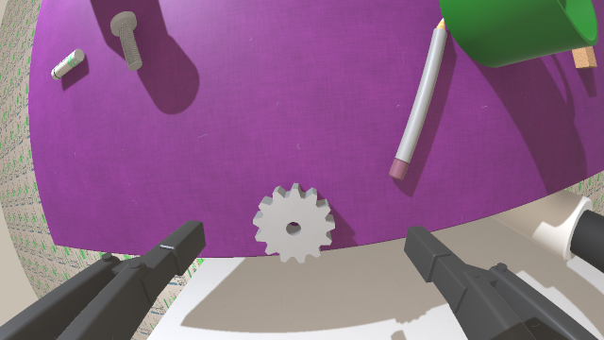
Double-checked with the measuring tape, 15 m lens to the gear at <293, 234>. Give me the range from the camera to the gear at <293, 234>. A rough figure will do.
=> 15 m can't be right. It looks like about 15cm.
